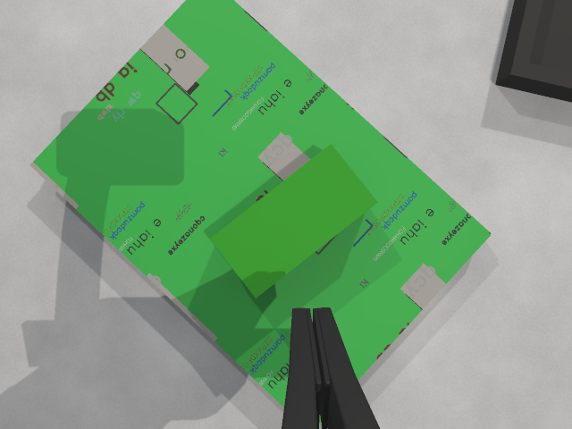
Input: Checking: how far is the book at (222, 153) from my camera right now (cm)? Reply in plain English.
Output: It's about 15.8 cm away.
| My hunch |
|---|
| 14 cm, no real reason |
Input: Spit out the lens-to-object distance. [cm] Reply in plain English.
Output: That's 15.8 cm.
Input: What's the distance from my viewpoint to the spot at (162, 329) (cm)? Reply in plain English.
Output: Looks like 16.6 cm.
